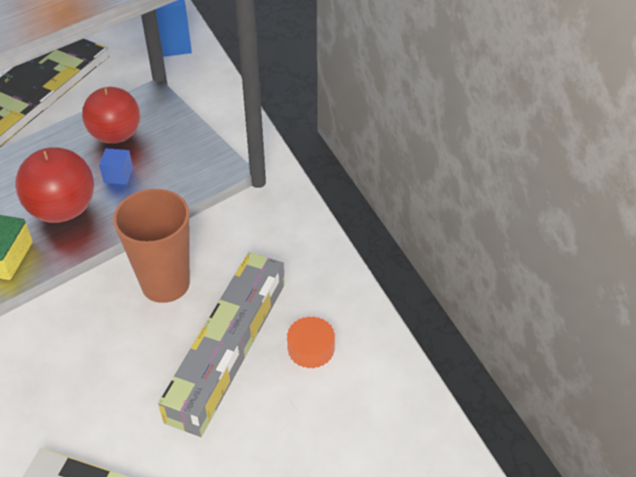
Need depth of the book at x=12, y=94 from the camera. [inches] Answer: around 44.9 in
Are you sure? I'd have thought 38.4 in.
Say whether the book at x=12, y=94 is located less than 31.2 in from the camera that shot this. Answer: nope
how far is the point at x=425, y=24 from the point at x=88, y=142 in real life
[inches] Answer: around 23.5 in
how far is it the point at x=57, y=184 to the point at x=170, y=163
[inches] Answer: around 6.2 in
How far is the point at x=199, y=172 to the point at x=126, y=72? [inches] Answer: around 9.6 in
